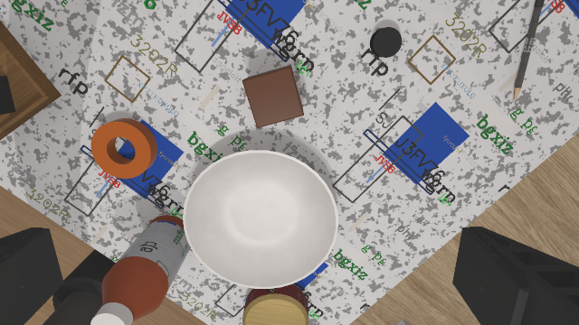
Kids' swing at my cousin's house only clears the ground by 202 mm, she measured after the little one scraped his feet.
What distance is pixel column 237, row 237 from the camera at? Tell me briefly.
Around 424 mm.
